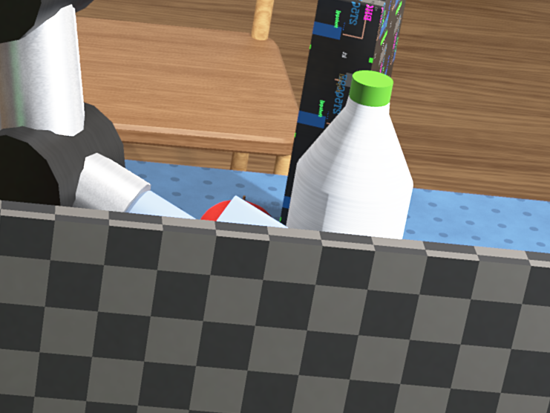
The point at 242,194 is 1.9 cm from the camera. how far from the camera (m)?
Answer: That 1.9 cm doesn't fit this picture. I'd estimate 1.93 metres.
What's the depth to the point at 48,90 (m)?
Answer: 1.35 metres.
